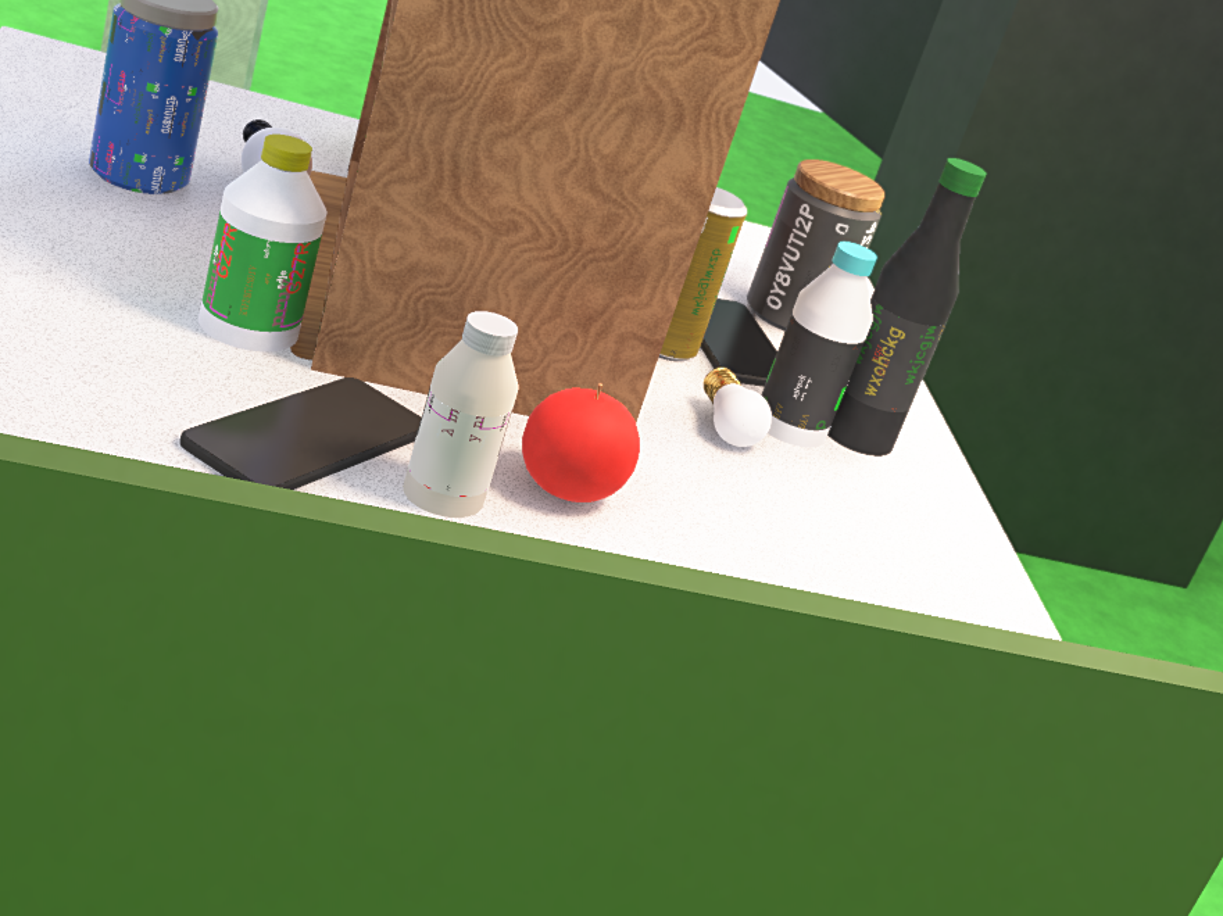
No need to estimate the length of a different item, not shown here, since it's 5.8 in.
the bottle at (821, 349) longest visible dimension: 6.2 in
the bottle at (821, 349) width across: 2.2 in
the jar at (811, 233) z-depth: 52.6 in
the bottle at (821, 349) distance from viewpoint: 45.2 in
